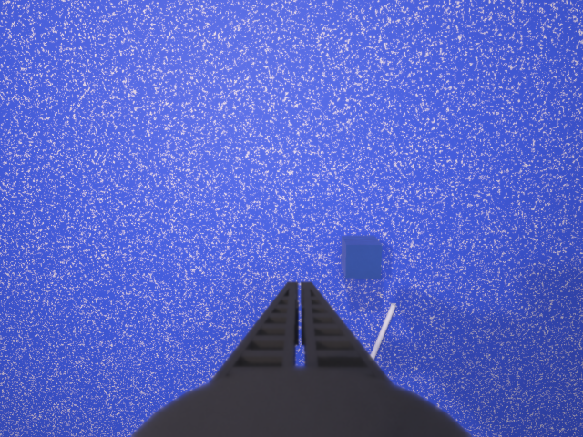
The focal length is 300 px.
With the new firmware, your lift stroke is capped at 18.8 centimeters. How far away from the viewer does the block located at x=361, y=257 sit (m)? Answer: 0.236 meters.
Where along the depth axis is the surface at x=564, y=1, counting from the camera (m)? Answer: 0.22 meters.
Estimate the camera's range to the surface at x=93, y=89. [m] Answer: 0.244 meters.
